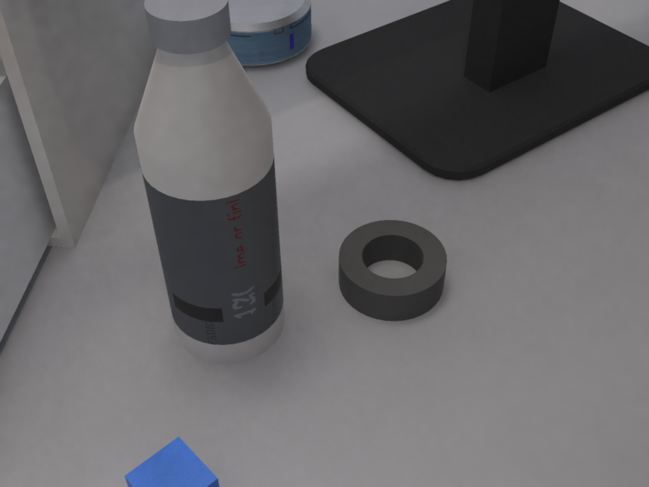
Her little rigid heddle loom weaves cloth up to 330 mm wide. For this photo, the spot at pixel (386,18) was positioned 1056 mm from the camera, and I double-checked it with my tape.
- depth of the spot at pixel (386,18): 1056 mm
